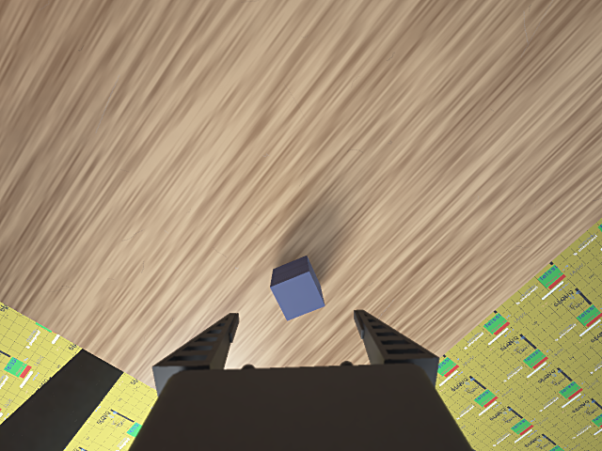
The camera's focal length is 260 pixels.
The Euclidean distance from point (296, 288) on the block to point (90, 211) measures 20 centimetres.
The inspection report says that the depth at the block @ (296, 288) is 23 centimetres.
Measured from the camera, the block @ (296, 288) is 23 centimetres away.
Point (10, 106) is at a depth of 22 centimetres.
